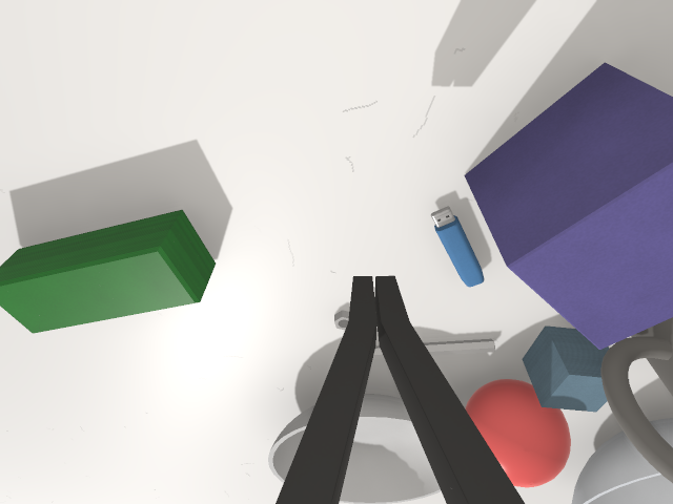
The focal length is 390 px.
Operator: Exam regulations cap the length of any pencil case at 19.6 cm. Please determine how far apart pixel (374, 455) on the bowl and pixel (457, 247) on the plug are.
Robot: ~20.4 cm
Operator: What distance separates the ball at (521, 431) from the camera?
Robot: ~20.3 cm
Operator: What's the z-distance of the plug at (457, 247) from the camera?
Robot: ~17 cm
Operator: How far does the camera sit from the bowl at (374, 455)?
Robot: ~29.9 cm
